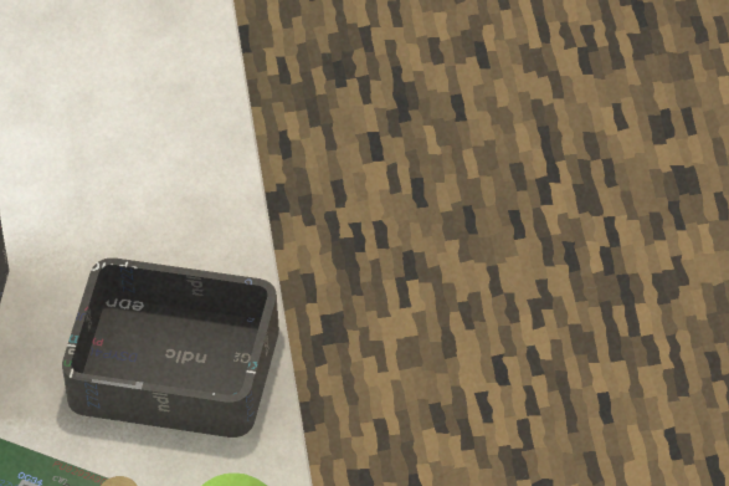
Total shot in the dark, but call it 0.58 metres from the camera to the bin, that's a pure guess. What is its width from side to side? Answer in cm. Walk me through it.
Depth ≈ 321.8 cm
Edge pixels: (71, 332), (269, 361)
Size in pixels = √((269 - 71)² + (361 - 332)²) = 200 px
Focal length ≈ 3780 px
Real size = depth × size in pixels / focal length = 321.8 × 200 / 3780 = 17.0 cm
